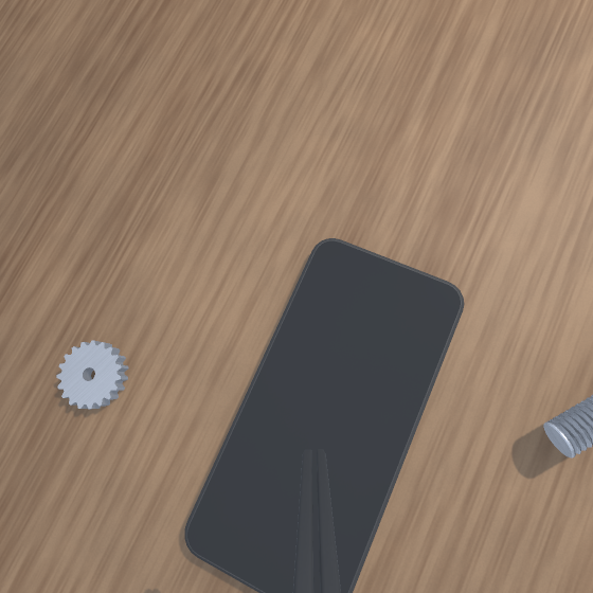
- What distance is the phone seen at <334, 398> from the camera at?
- 197 millimetres
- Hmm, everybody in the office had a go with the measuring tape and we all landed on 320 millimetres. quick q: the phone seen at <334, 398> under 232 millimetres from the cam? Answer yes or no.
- No
